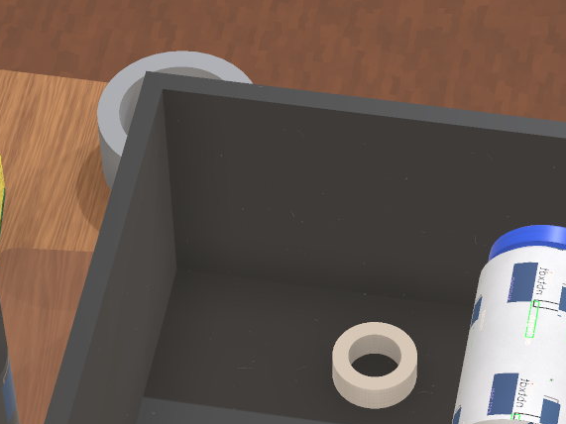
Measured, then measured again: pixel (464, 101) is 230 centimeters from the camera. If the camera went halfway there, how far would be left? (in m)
1.15
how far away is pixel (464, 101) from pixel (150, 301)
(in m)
1.04
